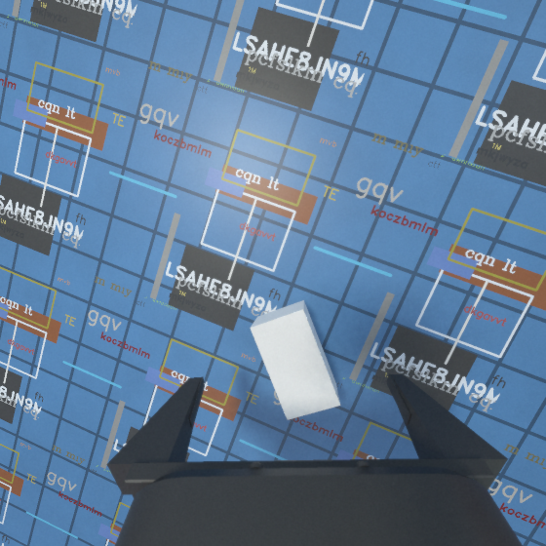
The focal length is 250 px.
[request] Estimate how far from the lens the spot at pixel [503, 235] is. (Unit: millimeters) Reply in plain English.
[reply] 150 mm or so.
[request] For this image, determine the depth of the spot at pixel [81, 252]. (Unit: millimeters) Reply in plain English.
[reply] About 187 mm from the camera.
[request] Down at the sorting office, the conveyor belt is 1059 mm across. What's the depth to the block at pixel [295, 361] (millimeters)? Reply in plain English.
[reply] 150 mm, roughly.
